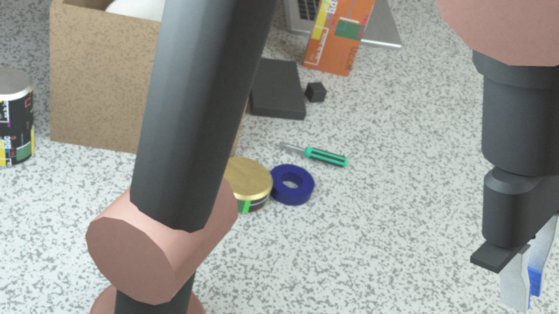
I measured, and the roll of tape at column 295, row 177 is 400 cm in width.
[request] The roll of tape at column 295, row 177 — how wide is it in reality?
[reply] Roughly 6.3 cm. The 400 cm figure must have the wrong number or unit.
